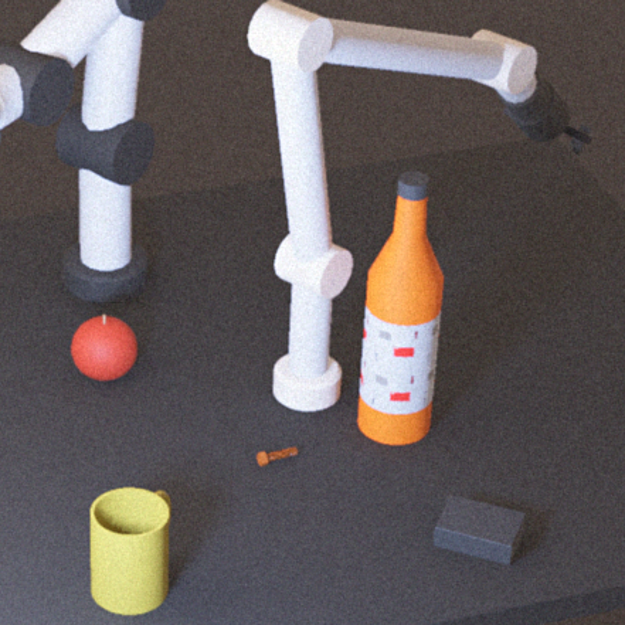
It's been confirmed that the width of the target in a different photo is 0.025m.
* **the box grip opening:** 0.08m
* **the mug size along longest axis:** 0.12m
